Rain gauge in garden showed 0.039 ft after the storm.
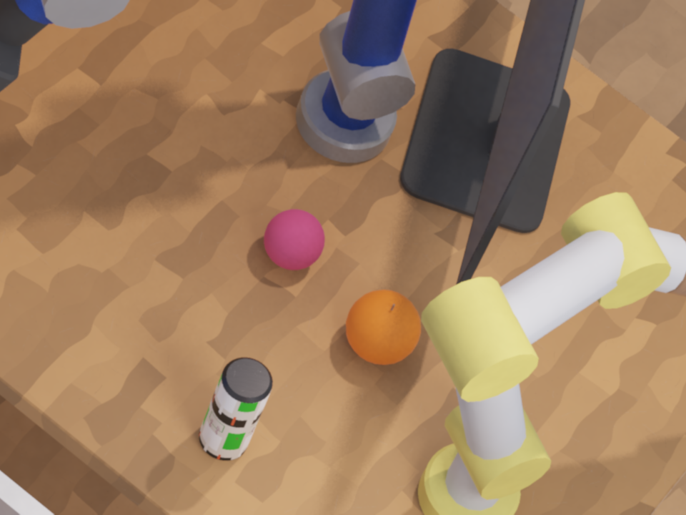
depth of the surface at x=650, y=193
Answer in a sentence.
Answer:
Seen from the camera, the surface at x=650, y=193 lies at a depth of 10.5 ft.
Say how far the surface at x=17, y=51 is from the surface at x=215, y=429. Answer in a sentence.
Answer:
Going straight from the surface at x=17, y=51 to the surface at x=215, y=429 covers 1.4 ft.
